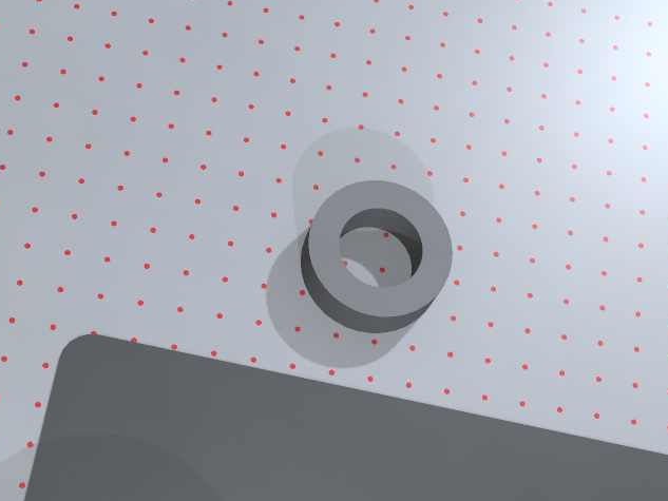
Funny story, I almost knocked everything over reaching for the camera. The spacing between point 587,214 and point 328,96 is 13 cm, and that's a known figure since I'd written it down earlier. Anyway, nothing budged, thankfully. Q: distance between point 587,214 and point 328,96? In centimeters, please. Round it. 13 cm.
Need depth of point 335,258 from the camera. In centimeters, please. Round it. 65 cm.
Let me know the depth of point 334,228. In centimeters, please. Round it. 66 cm.
